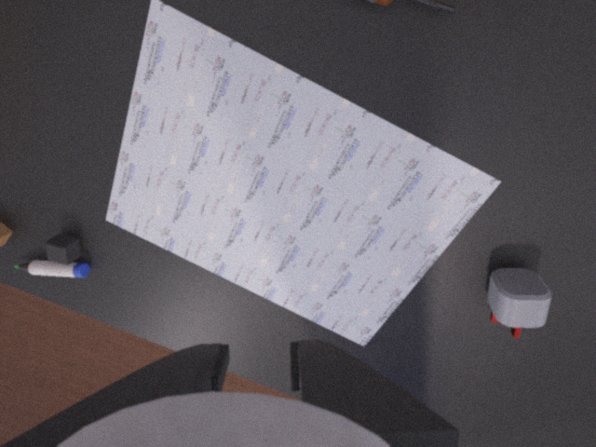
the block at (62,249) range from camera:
0.36 m
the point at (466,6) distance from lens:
0.232 m
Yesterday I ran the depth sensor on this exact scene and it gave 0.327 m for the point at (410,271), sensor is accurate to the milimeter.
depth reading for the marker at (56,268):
0.386 m
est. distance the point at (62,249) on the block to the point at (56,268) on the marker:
0.042 m
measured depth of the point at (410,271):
0.327 m
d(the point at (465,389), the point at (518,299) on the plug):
0.16 m
